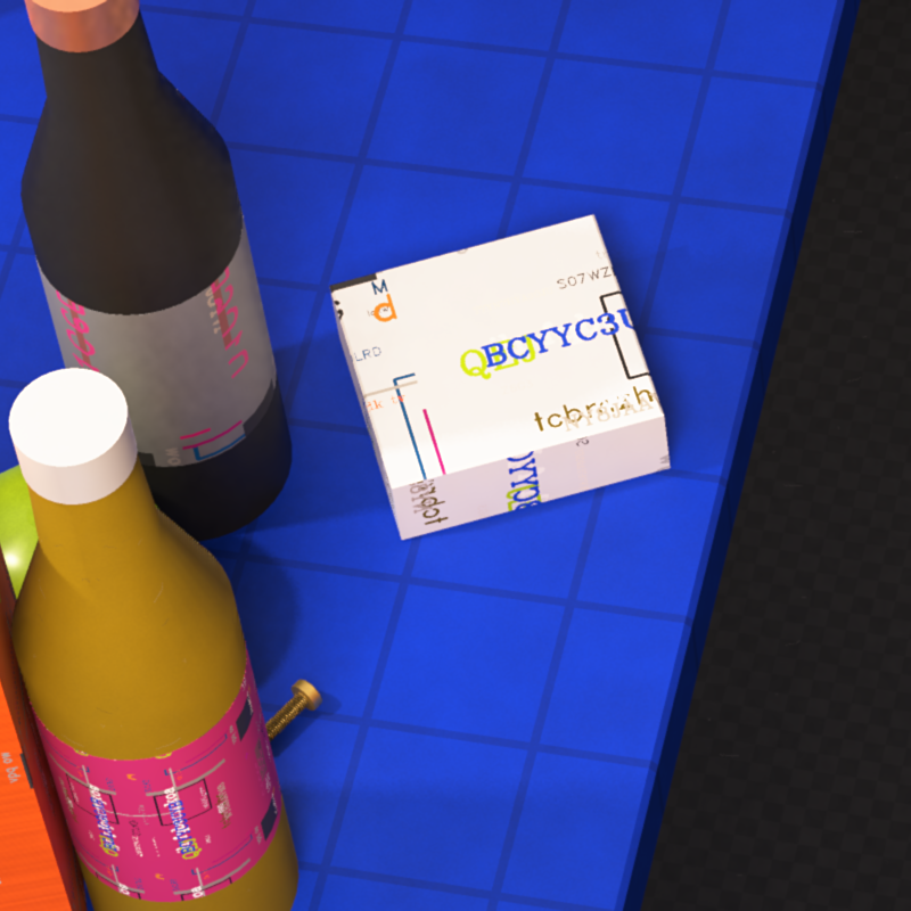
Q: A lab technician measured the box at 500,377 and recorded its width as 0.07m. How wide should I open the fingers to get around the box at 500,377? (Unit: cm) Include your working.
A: Physical span = 7.0 cm, as given
There's nothing to calculate: the width is 7.0 cm.
